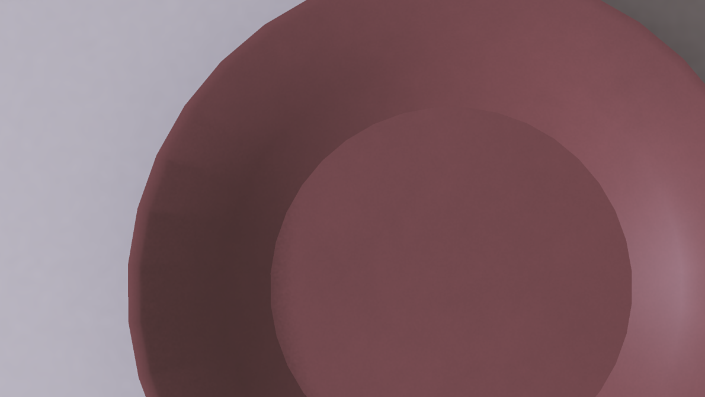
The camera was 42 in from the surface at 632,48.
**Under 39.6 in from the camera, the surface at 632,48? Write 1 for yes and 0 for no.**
0

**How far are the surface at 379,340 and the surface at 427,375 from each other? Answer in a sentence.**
It comes to 0.8 in.

